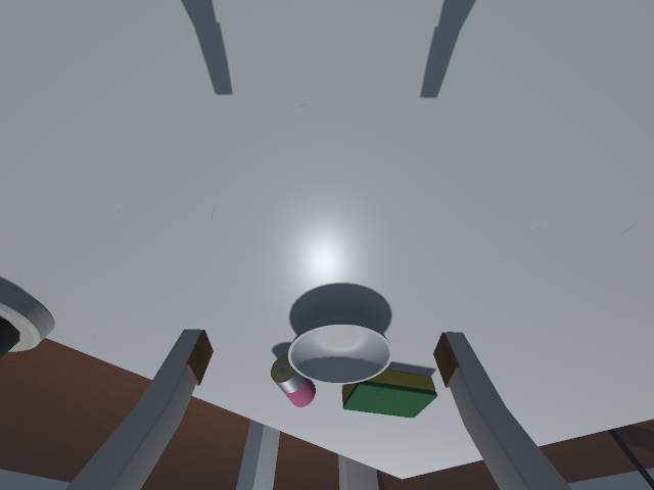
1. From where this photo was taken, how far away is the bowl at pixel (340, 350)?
0.293 m
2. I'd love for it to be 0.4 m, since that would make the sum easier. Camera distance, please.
0.293 m
